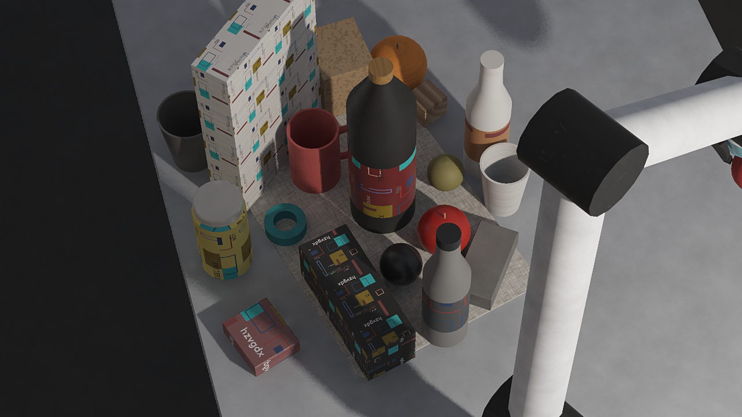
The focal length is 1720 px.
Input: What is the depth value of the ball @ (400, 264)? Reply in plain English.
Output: In camera coordinates, the ball @ (400, 264) has a depth of 7.3 feet.
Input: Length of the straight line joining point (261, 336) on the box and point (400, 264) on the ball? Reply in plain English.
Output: The Euclidean distance from point (261, 336) on the box to point (400, 264) on the ball measures 0.7 feet.
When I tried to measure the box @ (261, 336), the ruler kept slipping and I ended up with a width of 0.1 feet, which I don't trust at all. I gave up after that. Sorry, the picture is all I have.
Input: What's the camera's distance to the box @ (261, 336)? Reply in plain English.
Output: The box @ (261, 336) is at a depth of 7.2 feet.
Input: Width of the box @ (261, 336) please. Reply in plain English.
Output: For the box @ (261, 336), the width is 0.2 feet.
